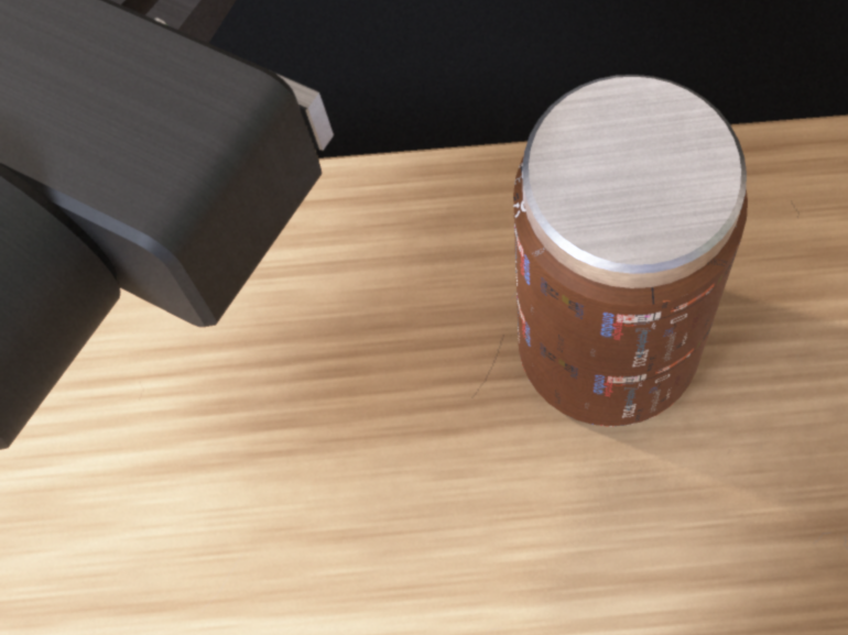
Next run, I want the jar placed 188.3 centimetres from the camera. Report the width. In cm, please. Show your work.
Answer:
Distance from the camera ≈ 42.0 cm
Edges: (515, 214), (725, 284)
Size in pixels = √((725 − 515)² + (284 − 214)²) = 221 px
Focal length ≈ 1320 px
Actual size = distance from the camera × size in pixels ÷ focal length = 42.0 × 221 ÷ 1320 = 7.0 cm
